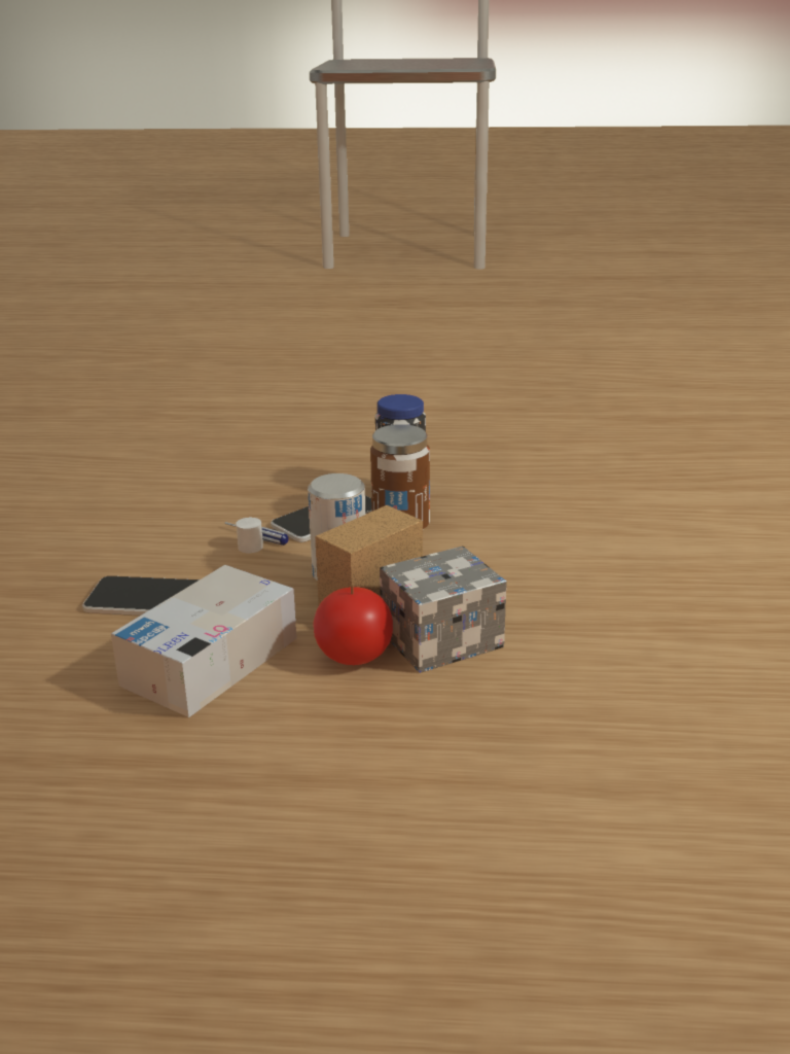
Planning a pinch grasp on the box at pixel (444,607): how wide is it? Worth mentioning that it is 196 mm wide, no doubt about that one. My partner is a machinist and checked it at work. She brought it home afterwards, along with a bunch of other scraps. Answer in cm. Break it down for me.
Physical span ≈ 19.6 cm (given)
There's nothing to calculate: the width is 19.6 cm.
